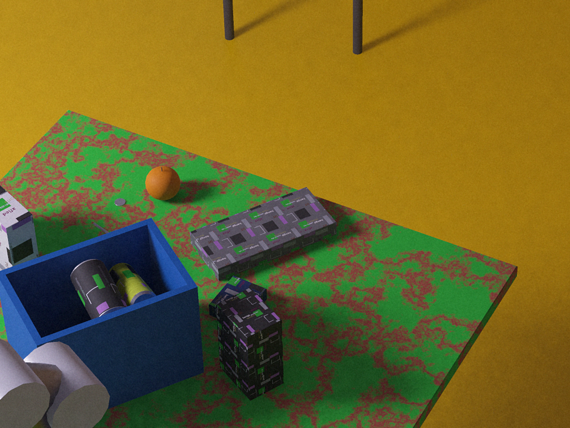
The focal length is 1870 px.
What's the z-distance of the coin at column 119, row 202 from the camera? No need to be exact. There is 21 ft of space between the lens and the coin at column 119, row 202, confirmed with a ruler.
21 ft

